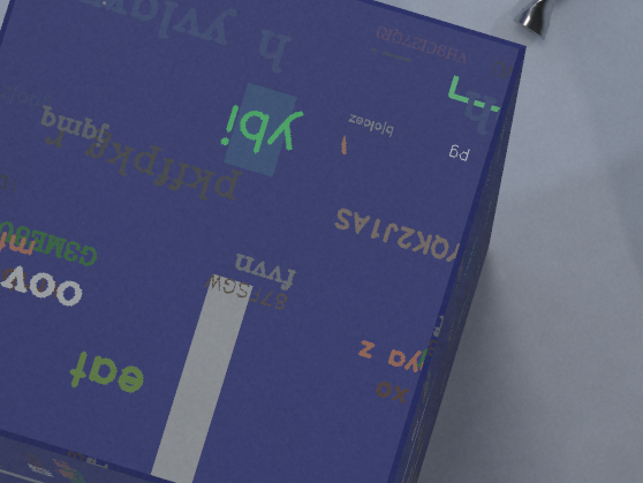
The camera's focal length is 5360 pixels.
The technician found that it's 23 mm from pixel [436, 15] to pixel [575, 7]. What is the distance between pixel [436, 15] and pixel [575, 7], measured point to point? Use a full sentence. The Euclidean distance from pixel [436, 15] to pixel [575, 7] measures 23 mm.
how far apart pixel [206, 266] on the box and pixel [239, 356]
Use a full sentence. The vector from pixel [206, 266] on the box to pixel [239, 356] has a length of 12 mm.
